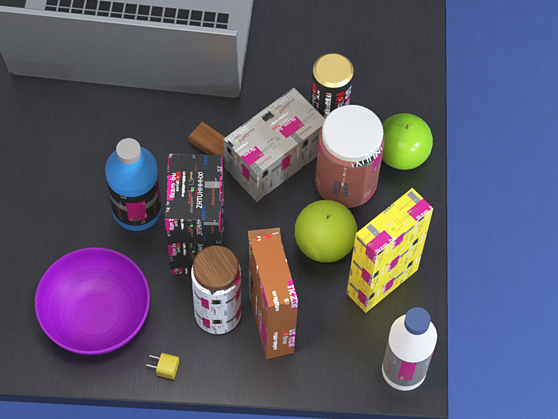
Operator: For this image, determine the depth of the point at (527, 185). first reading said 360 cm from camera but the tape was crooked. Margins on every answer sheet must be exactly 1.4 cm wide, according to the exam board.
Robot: Estimated at 279 cm.
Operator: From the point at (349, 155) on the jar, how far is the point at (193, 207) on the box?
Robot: I'd say 21 cm.
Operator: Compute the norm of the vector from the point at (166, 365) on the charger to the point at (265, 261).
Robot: roughly 21 cm
